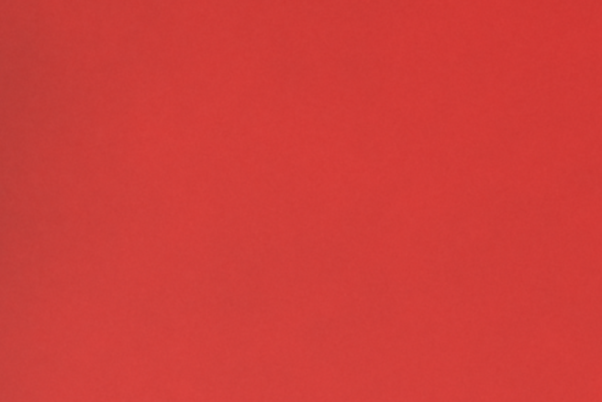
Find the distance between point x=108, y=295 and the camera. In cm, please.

Point x=108, y=295 sits about 61.4 centimetres away.

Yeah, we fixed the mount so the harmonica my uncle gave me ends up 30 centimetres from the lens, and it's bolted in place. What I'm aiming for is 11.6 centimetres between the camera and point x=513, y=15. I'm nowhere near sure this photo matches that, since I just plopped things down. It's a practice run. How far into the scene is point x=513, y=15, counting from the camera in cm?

About 68.4 centimetres.

